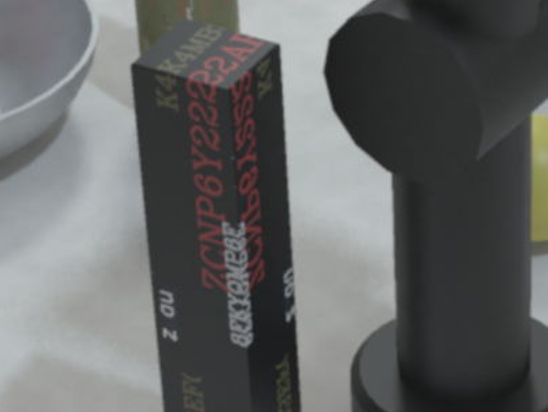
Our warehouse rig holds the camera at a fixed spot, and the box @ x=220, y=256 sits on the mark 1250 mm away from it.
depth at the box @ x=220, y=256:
1250 mm
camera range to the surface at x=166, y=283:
1281 mm
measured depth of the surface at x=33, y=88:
1658 mm
